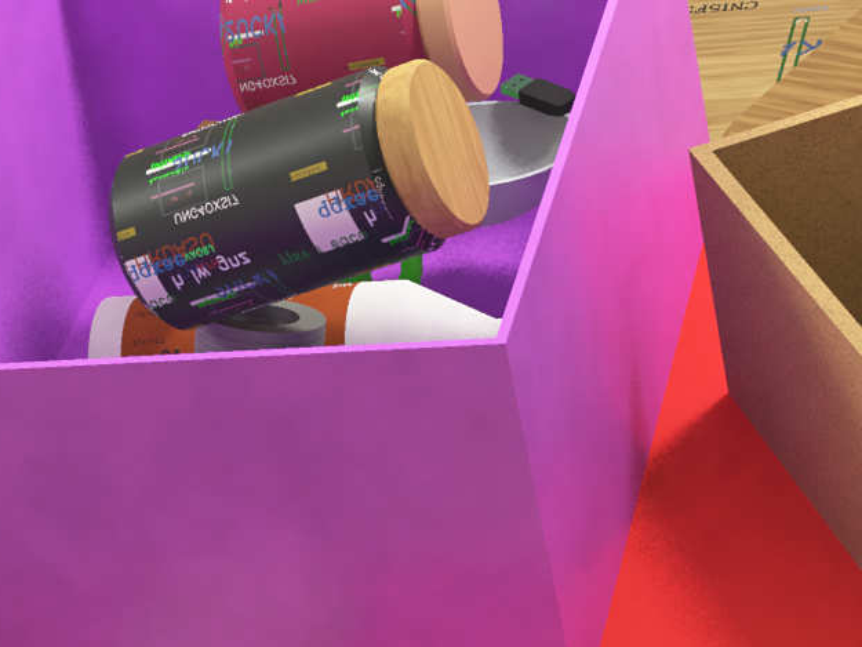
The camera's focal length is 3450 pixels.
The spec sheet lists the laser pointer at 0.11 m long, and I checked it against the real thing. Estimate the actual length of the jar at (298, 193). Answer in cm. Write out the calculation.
Distance ≈ 137.7 cm
Edges: (116, 254), (478, 133)
Size in pixels = √((478 - 116)² + (254 - 133)²) = 382 px
Physical size = distance × size in pixels / focal length = 137.7 × 382 / 3450 = 15.2 cm
